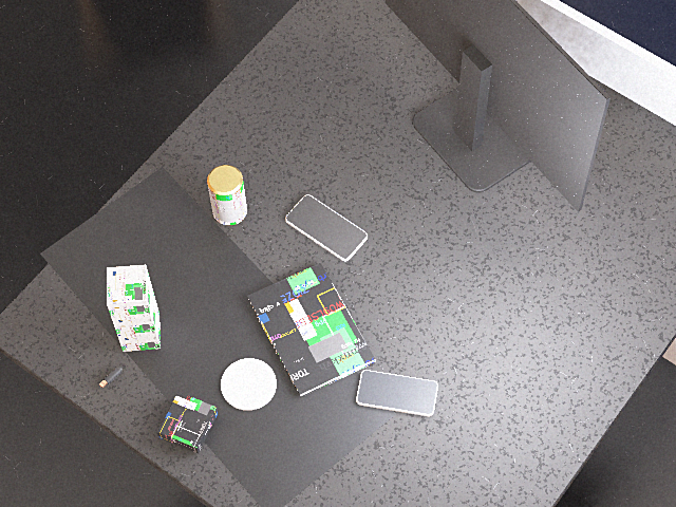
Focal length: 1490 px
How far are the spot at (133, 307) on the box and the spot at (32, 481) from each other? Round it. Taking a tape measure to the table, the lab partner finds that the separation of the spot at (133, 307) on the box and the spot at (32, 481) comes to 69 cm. 69 cm
